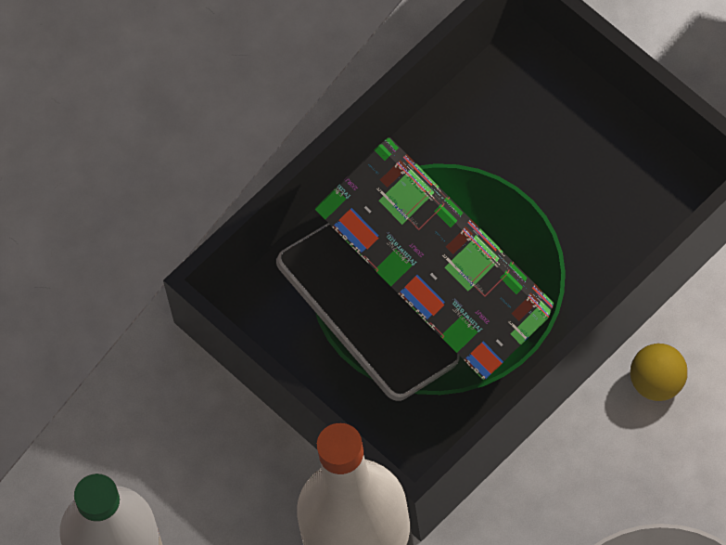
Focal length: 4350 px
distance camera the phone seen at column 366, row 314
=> 319 cm
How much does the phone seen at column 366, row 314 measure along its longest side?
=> 14 cm
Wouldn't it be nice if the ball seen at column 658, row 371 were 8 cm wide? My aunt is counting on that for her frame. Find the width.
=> 4 cm
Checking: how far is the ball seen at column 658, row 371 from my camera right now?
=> 320 cm
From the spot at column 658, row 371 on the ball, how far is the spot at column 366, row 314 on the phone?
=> 22 cm
